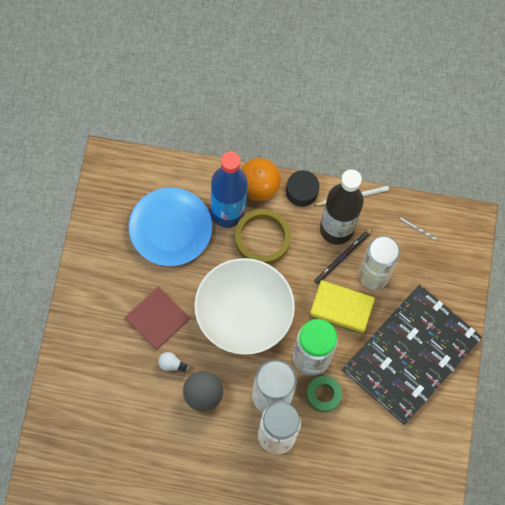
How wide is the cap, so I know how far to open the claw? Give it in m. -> 0.06 m
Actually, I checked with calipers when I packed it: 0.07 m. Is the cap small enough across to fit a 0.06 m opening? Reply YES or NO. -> NO
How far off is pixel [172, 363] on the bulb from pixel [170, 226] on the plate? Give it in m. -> 0.31 m
